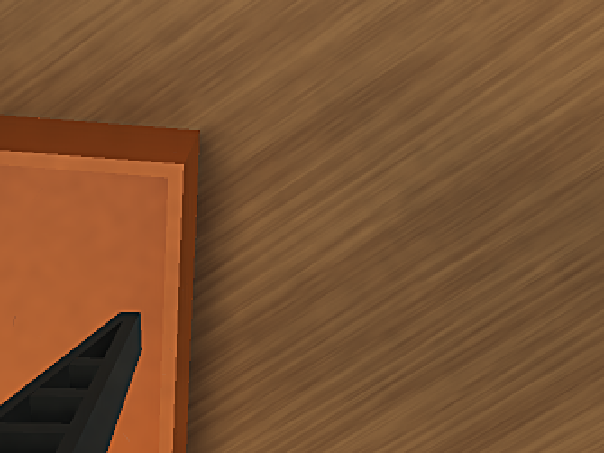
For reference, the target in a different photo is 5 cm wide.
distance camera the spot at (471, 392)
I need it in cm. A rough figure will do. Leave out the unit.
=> 33
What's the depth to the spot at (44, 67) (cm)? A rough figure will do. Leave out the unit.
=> 29
